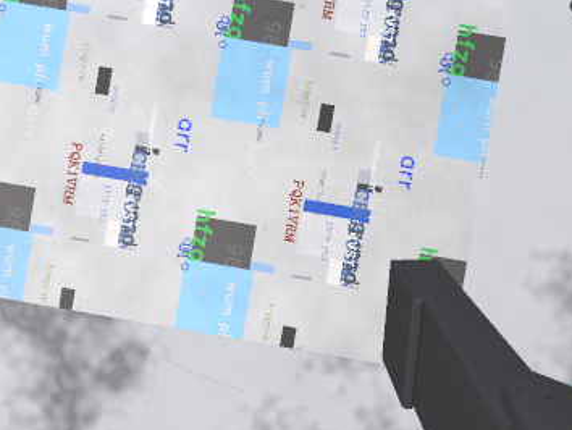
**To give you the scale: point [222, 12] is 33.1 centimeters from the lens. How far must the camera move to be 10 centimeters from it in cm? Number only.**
23.1

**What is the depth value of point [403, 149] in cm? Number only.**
33.9

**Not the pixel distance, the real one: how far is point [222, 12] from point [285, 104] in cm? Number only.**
4.9

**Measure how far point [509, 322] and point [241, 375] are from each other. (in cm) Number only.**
12

